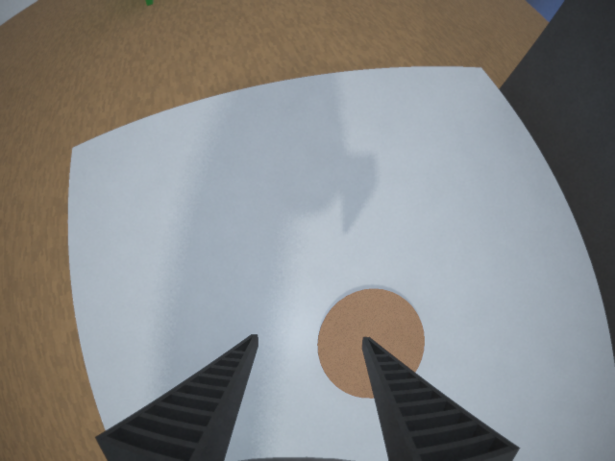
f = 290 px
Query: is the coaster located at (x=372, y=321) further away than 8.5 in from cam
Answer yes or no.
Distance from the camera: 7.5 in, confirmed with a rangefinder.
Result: no
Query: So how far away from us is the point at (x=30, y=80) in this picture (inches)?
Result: 37.3 in
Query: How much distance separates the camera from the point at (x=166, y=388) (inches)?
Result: 6.5 in
